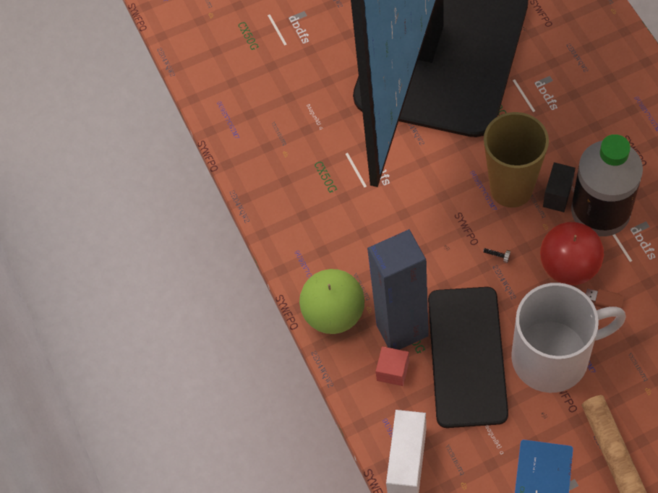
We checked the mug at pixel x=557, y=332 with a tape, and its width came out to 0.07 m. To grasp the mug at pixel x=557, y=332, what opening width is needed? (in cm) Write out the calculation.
Actual size ≈ 7.0 cm (as stated)
So the width is 7.0 cm.
